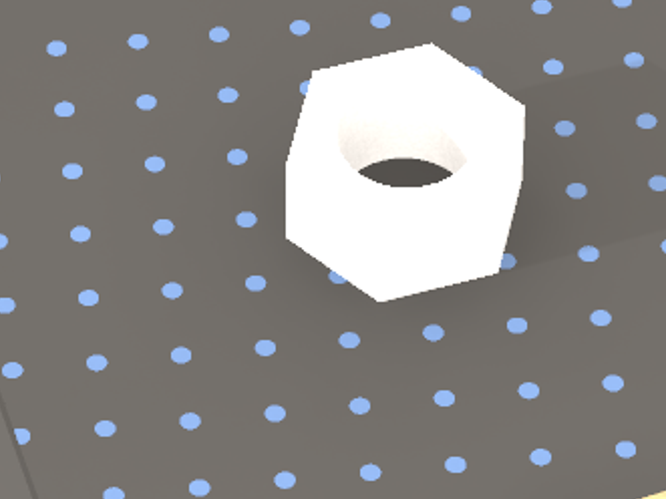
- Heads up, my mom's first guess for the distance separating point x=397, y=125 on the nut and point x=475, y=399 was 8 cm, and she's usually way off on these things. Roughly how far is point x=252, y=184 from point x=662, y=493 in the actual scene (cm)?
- 12.3 cm
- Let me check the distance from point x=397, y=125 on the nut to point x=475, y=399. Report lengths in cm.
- 5.8 cm
